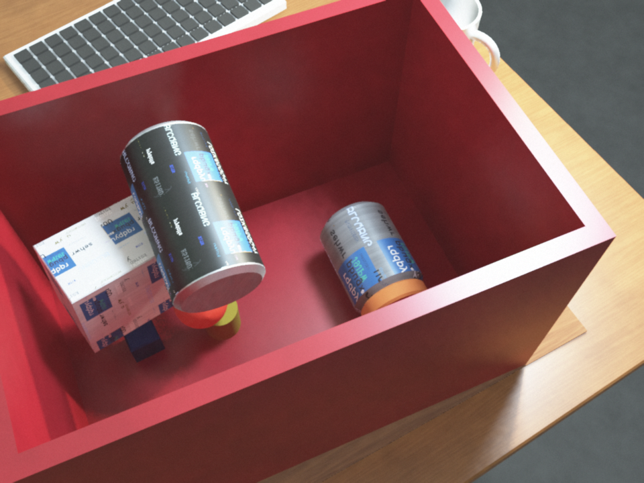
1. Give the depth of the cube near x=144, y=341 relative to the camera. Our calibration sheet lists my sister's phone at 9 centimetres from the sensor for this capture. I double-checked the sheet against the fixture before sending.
61 centimetres
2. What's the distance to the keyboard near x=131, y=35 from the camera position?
81.6 centimetres
